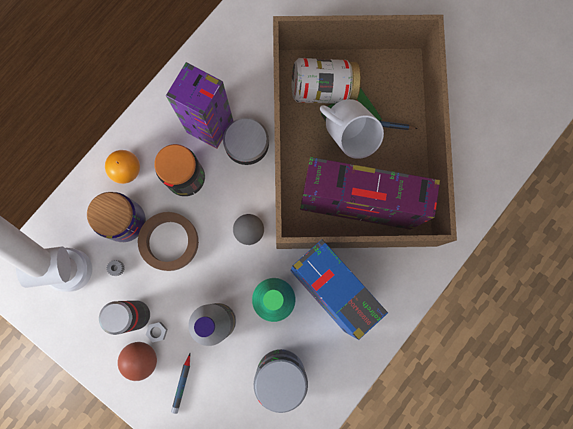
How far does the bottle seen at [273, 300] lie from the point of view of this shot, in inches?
32.5 inches
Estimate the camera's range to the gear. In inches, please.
40.2 inches
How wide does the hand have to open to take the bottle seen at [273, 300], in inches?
2.7 inches
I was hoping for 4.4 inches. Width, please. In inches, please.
2.7 inches
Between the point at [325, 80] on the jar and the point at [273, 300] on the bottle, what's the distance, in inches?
15.7 inches
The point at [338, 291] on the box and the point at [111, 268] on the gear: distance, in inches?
17.2 inches
